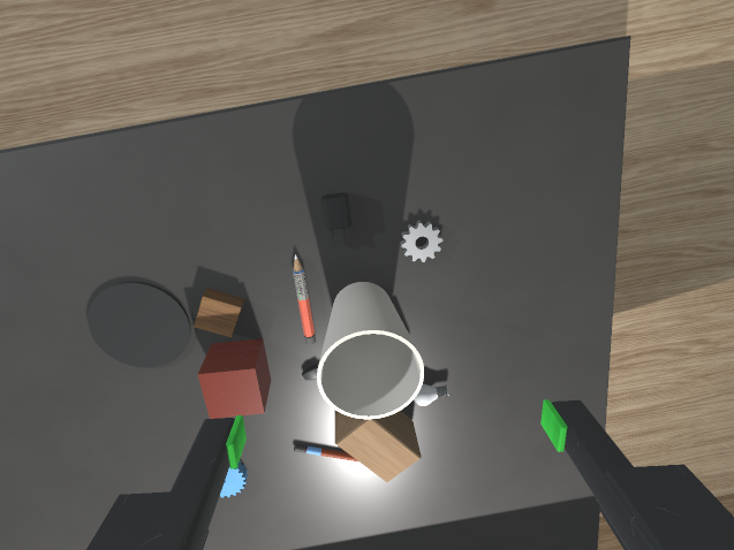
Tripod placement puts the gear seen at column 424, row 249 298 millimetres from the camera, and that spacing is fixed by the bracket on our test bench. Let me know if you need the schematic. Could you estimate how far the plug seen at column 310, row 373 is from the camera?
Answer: 331 millimetres from the camera.
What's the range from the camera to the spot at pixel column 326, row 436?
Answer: That's 364 millimetres.
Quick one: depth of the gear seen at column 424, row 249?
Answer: The answer is 298 millimetres.
